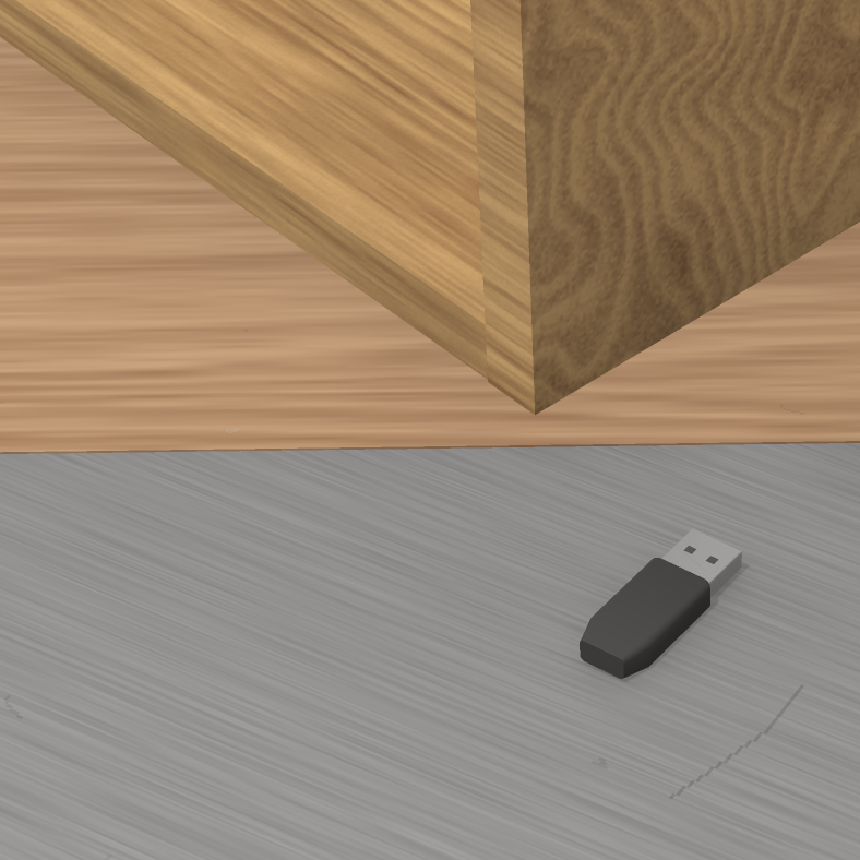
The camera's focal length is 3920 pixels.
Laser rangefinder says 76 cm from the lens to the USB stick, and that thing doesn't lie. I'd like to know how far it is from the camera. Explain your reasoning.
Distance from the camera = 76.0 cm (your figure)
Answer: 76.0 cm
